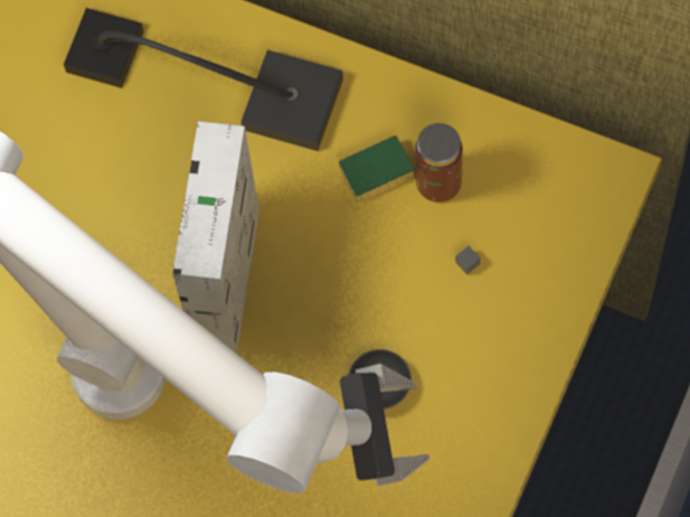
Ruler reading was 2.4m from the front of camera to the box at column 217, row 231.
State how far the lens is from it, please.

2.4m

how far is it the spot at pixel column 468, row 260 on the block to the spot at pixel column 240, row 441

0.5m

